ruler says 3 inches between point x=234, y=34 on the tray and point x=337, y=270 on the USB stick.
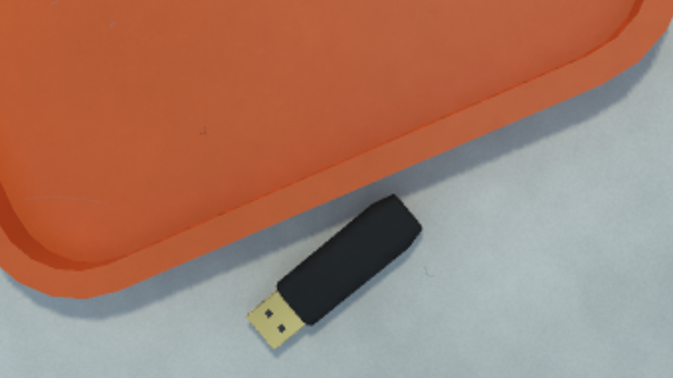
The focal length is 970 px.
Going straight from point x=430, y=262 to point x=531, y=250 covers 1 inch.
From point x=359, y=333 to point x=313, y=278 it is 1 inch.
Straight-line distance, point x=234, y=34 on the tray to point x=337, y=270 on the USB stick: 3 inches.
